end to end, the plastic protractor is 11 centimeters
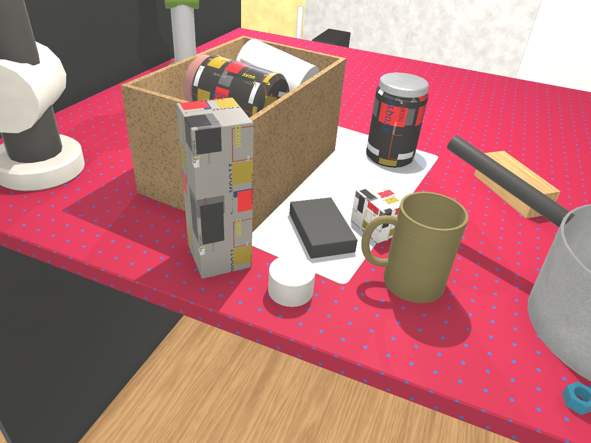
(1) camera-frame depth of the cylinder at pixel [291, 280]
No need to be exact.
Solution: 55 centimeters.
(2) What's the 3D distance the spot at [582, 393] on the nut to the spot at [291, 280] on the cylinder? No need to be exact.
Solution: 32 centimeters.
